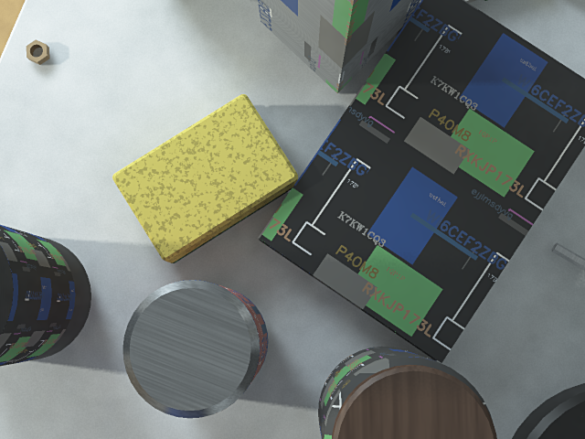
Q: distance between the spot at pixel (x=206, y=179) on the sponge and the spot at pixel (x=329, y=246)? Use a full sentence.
The 3D distance between the spot at pixel (x=206, y=179) on the sponge and the spot at pixel (x=329, y=246) comes to 3.3 inches.
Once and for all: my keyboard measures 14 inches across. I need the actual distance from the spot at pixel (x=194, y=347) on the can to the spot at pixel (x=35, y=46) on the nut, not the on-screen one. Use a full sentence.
Measured point to point, the spot at pixel (x=194, y=347) on the can and the spot at pixel (x=35, y=46) on the nut are 9.8 inches apart.
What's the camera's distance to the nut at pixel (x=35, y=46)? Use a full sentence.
The camera is separated from the nut at pixel (x=35, y=46) by 22 inches.
